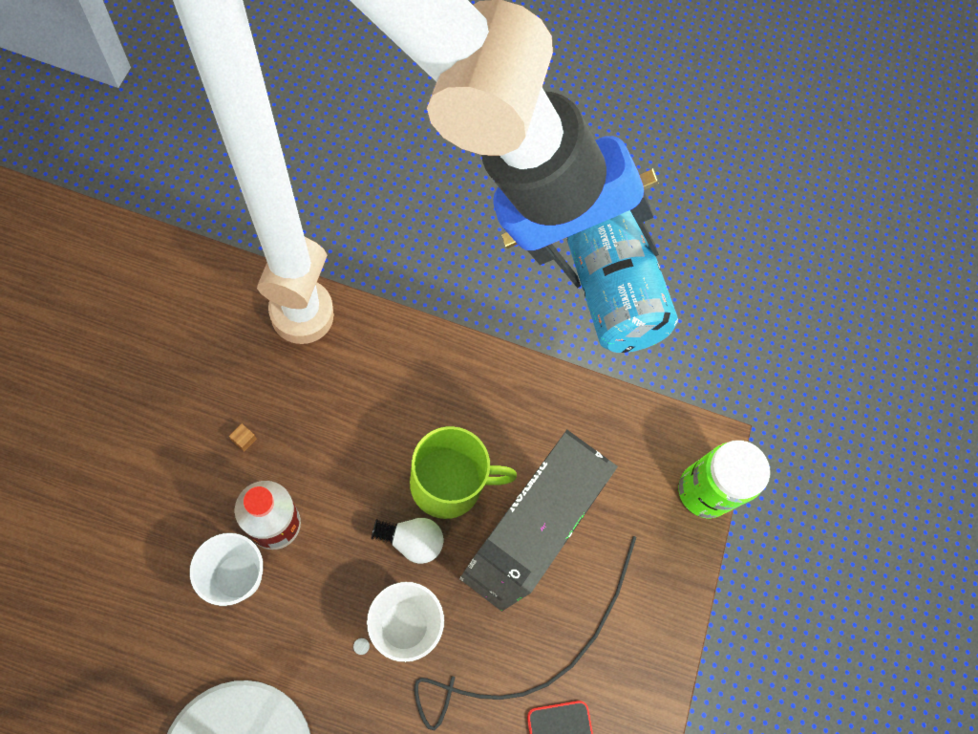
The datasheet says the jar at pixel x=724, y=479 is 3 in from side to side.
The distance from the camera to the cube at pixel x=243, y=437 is 46 in.
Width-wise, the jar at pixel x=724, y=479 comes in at 3 in.
